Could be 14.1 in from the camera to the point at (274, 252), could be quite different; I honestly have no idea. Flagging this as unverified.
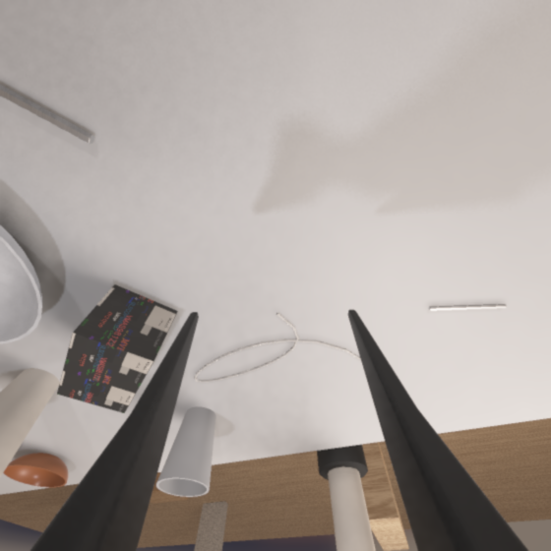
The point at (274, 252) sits 9.5 in from the camera.
